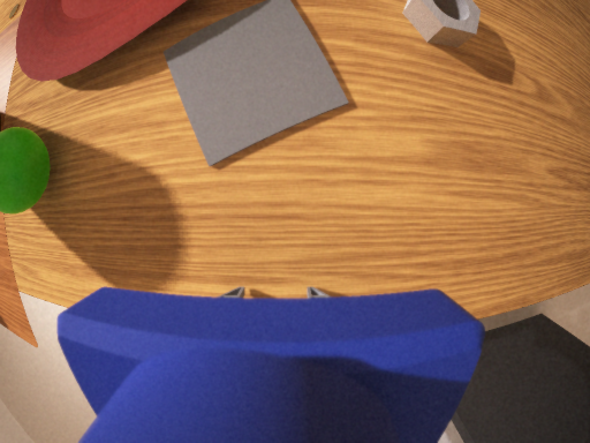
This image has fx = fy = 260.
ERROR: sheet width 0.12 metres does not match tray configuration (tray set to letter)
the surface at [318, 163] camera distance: 0.119 metres
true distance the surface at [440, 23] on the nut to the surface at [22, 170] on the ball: 0.238 metres
